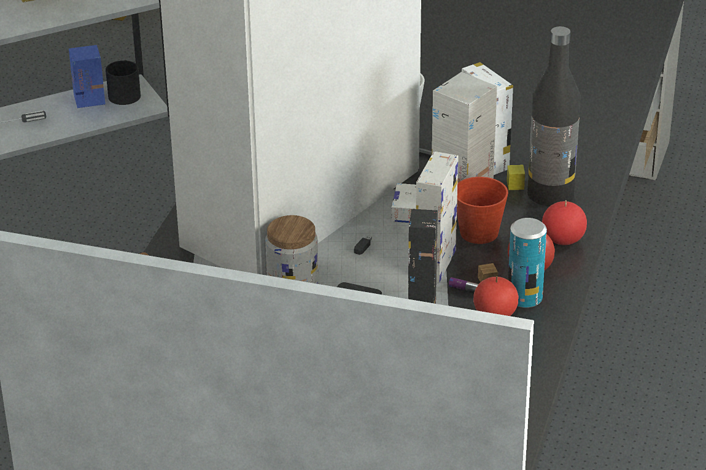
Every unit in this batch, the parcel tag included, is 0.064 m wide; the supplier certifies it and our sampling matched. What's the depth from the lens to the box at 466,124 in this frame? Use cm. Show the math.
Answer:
Actual size ≈ 10.1 cm
Edge pixels: (432, 126), (494, 128)
Size in the image = √((494 − 432)² + (128 − 126)²) = 62 px
Focal length ≈ 1880 px
Distance from the camera = focal length × actual size ÷ size in the image = 1880 × 10.1 ÷ 62 = 306.3 cm
